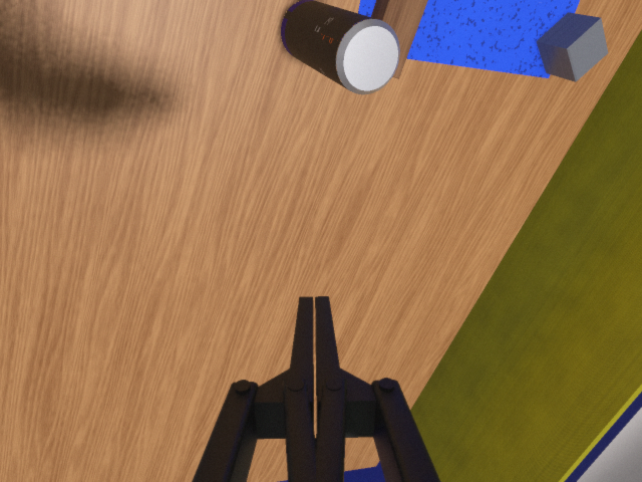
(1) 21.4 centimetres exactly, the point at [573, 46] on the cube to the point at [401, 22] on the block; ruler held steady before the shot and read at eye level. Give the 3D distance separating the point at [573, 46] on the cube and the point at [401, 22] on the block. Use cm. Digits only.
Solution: 21.4
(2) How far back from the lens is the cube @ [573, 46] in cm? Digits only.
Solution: 51.7
